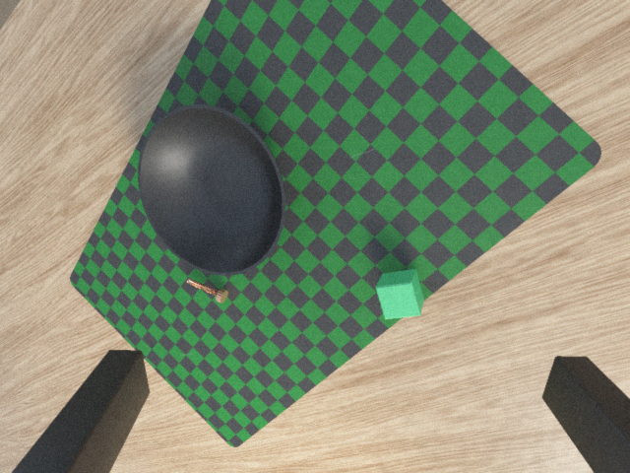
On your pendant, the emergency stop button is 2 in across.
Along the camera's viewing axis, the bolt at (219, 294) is 16.1 in out.
